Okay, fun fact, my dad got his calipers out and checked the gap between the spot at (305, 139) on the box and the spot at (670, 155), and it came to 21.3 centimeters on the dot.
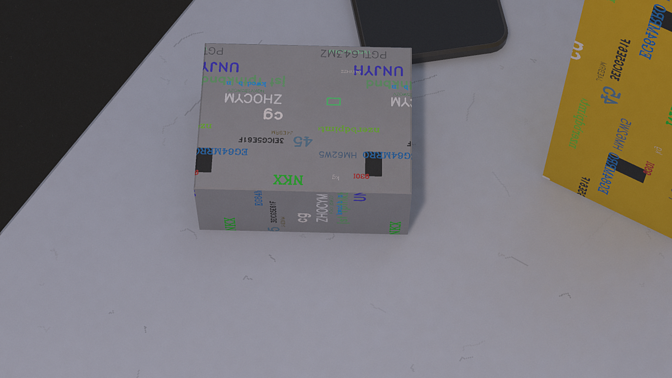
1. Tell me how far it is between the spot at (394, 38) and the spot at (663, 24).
25.5 centimeters
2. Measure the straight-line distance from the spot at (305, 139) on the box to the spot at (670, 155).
21.3 centimeters
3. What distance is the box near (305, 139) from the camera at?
95.2 centimeters
